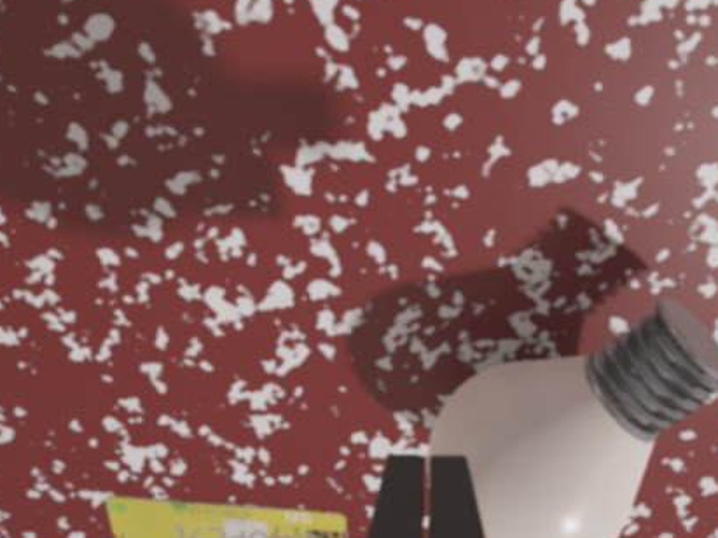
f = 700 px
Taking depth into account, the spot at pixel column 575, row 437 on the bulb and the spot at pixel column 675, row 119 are 81 mm apart.
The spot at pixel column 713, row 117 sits 163 mm from the camera.
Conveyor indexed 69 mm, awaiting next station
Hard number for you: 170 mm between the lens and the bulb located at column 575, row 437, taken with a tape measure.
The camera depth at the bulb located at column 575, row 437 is 170 mm.
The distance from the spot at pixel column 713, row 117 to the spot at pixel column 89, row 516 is 253 mm.
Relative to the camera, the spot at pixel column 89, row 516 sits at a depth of 278 mm.
